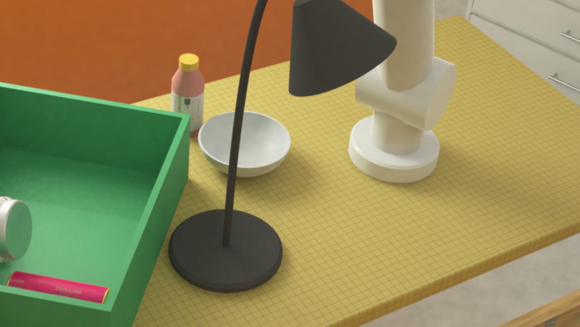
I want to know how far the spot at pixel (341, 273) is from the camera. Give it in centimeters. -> 149 centimetres
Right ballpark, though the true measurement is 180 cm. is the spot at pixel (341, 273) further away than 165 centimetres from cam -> yep
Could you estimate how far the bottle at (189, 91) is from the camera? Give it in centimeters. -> 198 centimetres
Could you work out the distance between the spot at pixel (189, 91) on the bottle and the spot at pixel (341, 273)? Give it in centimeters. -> 46 centimetres
